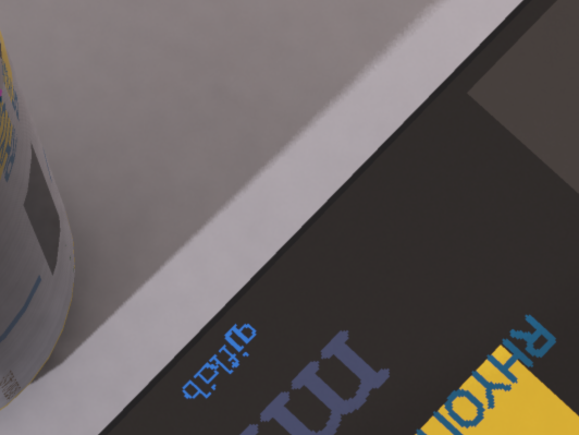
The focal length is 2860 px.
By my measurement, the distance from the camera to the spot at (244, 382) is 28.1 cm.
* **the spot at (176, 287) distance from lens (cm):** 50.3
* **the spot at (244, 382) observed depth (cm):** 28.1
